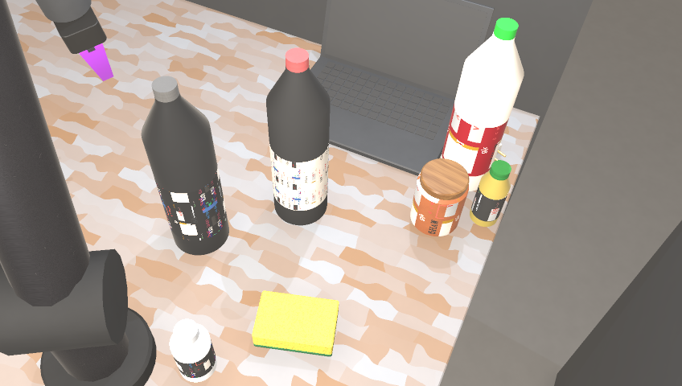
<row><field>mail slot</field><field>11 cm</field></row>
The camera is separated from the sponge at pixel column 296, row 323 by 84.2 cm.
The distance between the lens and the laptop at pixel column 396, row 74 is 118.8 cm.
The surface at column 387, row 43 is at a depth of 116.2 cm.
